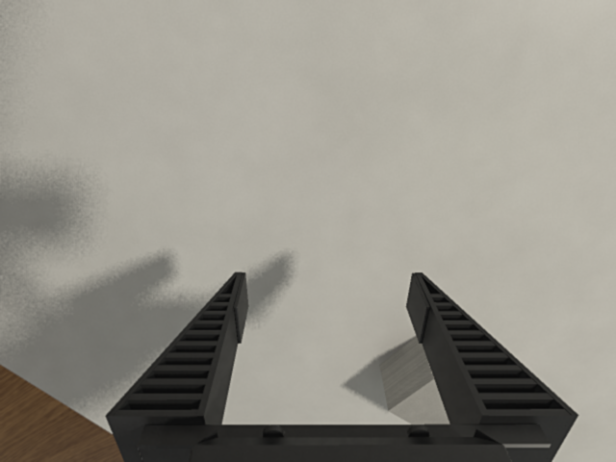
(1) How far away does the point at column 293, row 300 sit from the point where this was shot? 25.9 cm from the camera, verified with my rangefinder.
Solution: Based on your figure, 25.9 cm.
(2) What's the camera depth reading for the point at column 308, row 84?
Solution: It's 19 cm away.
